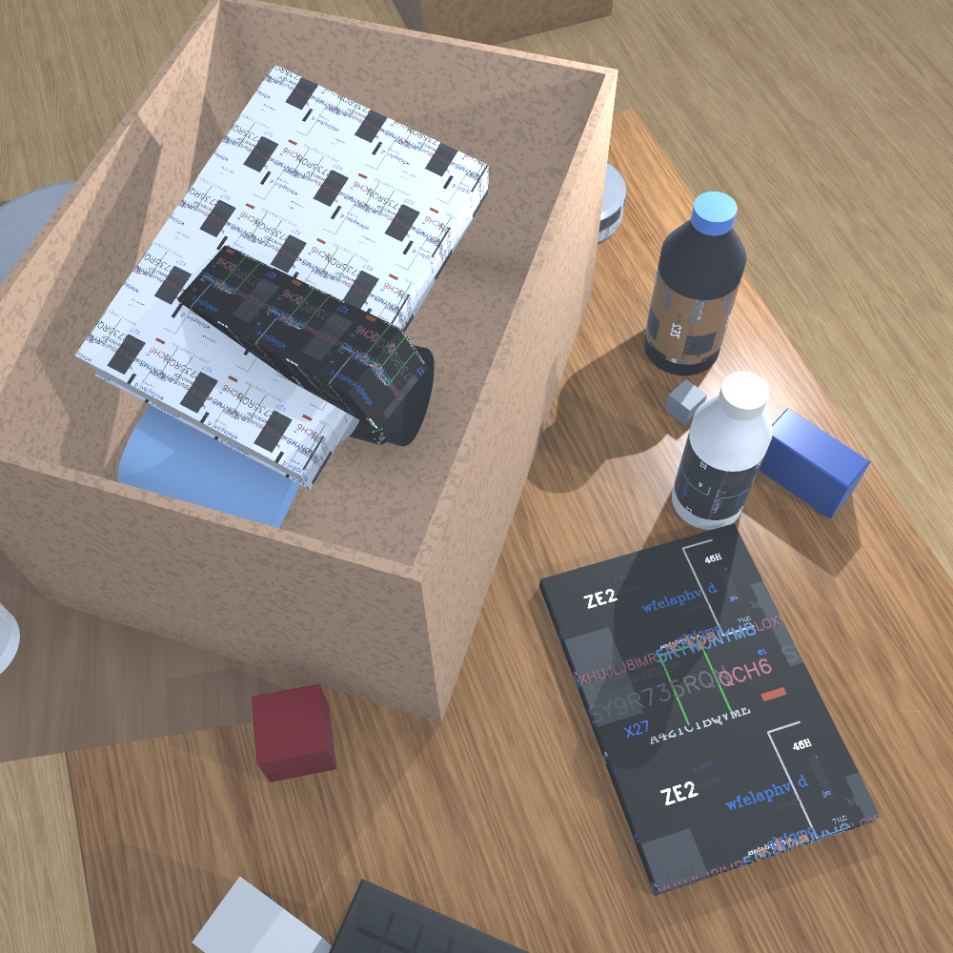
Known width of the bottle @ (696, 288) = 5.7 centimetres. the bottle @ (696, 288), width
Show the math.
Actual span = 5.7 cm (given)
No estimate is needed, so the answer is 5.7 cm.
